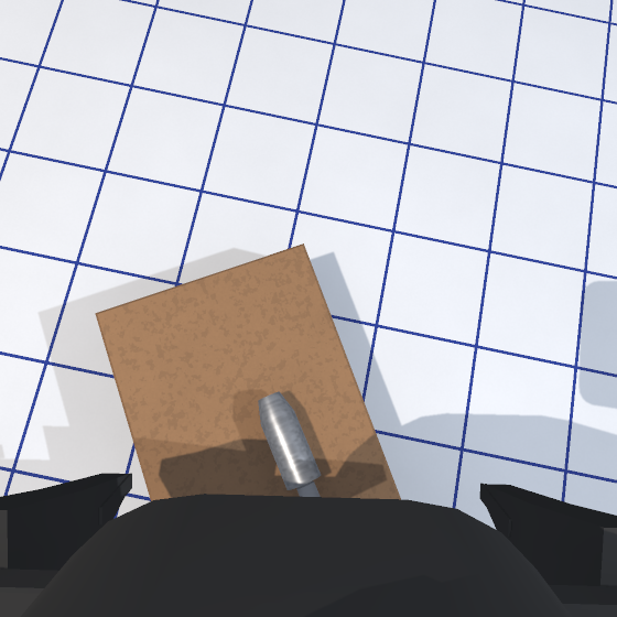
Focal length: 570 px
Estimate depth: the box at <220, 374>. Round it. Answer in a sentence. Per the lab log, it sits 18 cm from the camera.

The depth is 18 cm.

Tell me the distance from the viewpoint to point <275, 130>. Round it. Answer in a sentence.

That's 23 cm.

